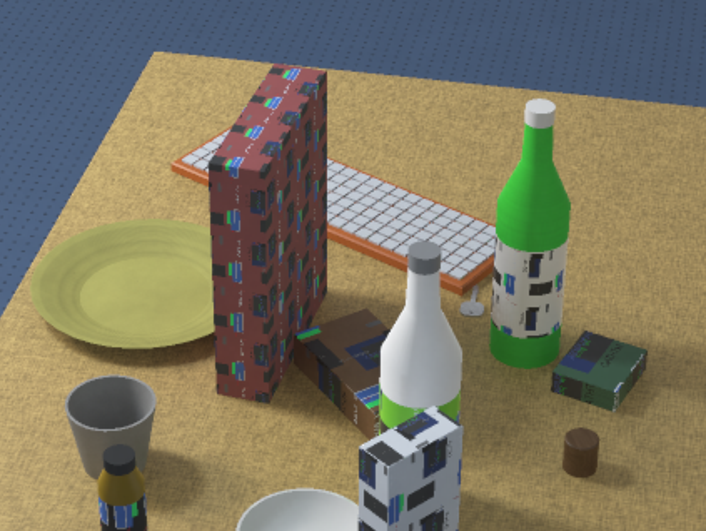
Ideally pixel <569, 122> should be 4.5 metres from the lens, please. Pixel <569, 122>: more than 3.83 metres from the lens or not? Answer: nope
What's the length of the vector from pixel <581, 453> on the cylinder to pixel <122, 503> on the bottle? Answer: 0.46 metres
